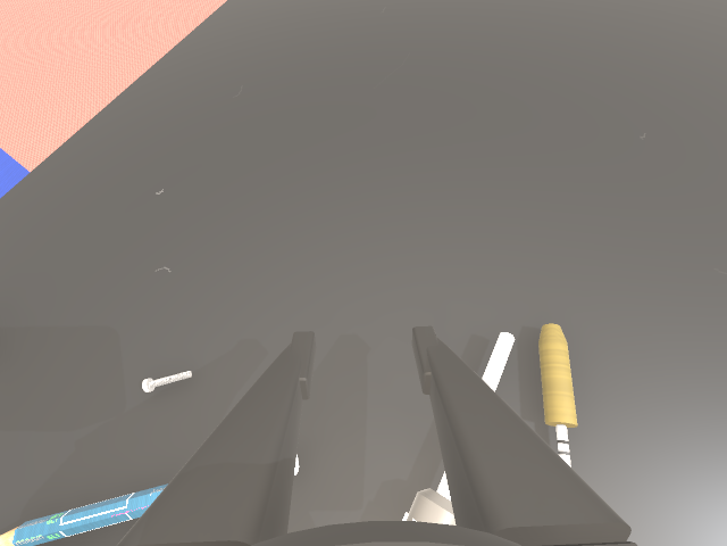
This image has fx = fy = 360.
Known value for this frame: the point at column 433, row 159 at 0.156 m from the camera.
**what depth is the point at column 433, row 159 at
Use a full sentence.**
In camera coordinates, the point at column 433, row 159 has a depth of 0.156 m.

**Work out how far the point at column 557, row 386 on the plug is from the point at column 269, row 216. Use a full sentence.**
Measured in 3D, the distance from the point at column 557, row 386 on the plug to the point at column 269, row 216 is 0.118 m.

